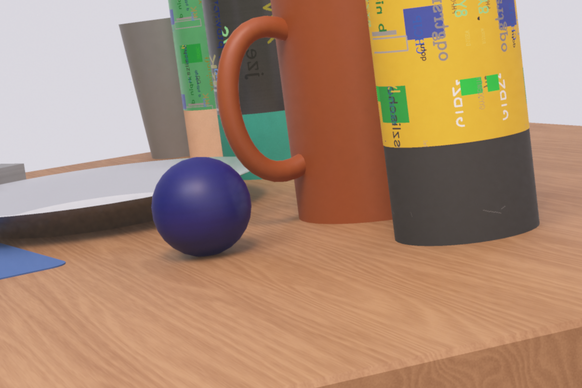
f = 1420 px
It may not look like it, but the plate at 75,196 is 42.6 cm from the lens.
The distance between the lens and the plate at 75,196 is 42.6 cm.
